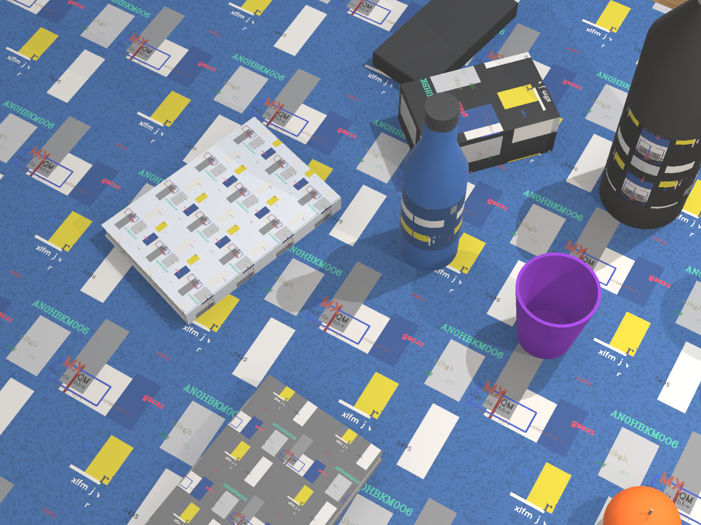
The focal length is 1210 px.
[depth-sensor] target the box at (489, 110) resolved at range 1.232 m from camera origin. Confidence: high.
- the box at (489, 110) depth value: 1.232 m
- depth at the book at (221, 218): 1.217 m
